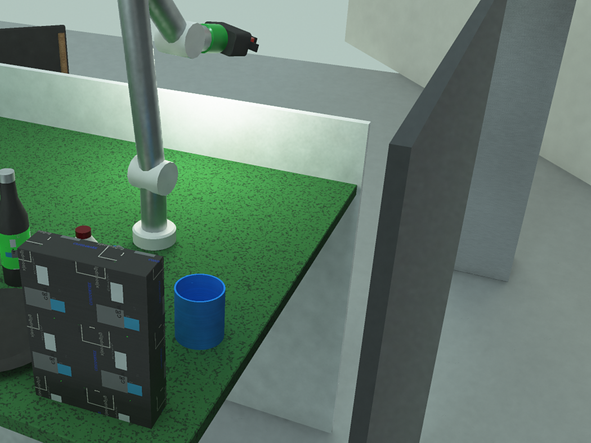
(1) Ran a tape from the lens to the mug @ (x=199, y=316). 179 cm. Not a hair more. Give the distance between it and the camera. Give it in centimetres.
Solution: 179 cm, as you mentioned.
